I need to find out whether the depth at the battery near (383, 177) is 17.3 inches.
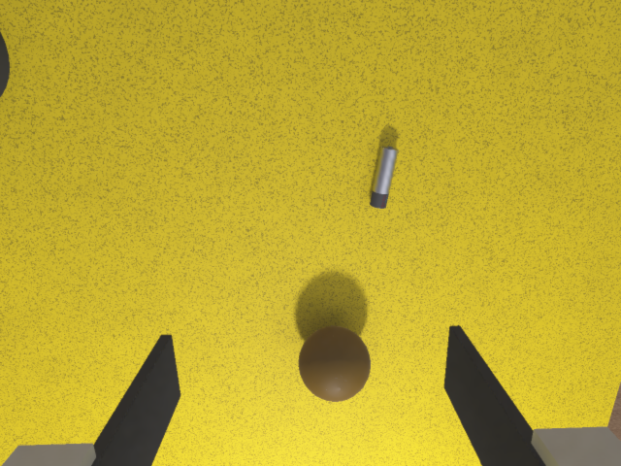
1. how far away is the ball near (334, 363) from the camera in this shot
13.4 inches
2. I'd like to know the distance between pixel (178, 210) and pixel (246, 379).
7.5 inches
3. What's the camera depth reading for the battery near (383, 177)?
13 inches
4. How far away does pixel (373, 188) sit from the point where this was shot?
13.4 inches
